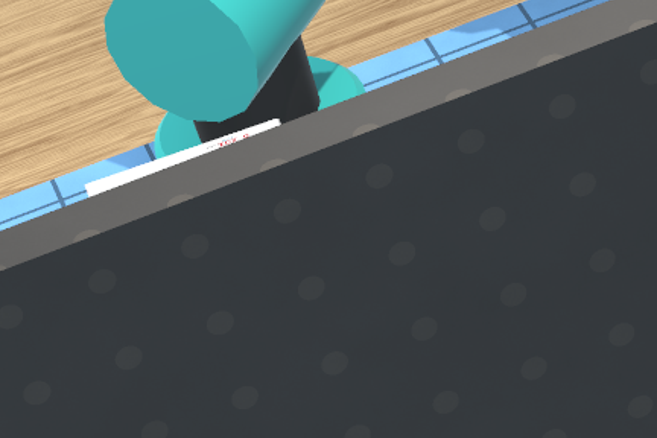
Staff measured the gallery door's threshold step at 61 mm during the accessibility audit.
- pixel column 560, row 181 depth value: 1194 mm.
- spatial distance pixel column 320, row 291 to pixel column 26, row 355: 90 mm.
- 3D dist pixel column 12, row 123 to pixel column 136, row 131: 132 mm.
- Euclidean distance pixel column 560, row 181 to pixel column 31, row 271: 163 mm.
